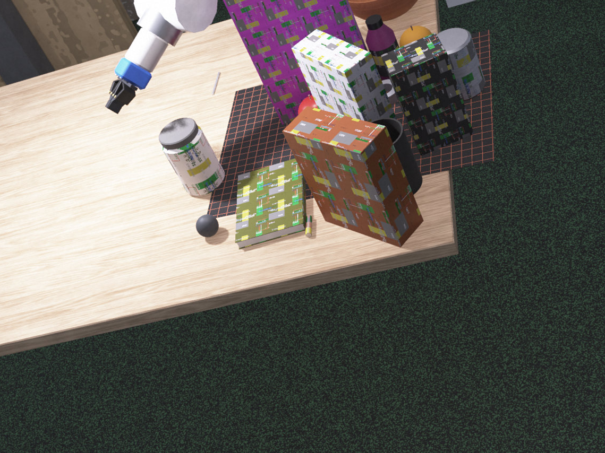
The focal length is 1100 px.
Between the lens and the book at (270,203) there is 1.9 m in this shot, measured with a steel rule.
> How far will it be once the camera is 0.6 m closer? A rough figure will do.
1.3 m
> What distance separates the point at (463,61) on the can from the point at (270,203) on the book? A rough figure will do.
0.4 m
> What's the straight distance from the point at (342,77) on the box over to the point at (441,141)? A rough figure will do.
0.2 m
